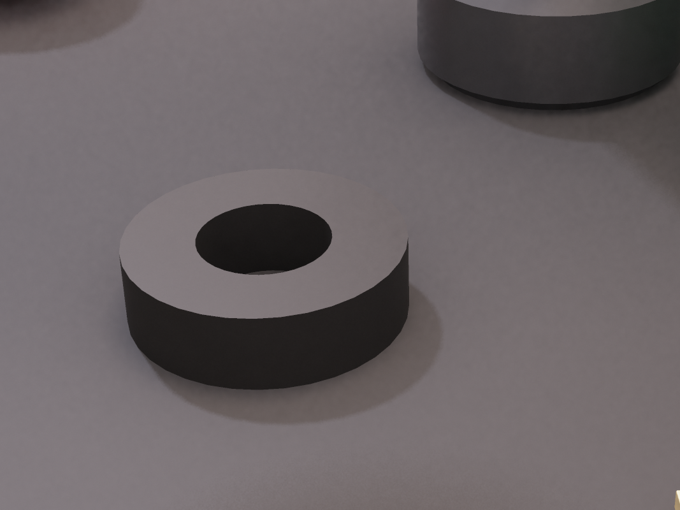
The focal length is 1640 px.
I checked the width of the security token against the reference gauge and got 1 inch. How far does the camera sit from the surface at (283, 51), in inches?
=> 20.3 inches.
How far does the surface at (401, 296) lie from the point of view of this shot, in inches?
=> 14.8 inches.
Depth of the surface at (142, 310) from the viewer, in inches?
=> 14.5 inches.
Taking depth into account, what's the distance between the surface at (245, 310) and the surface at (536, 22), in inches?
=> 5.8 inches.
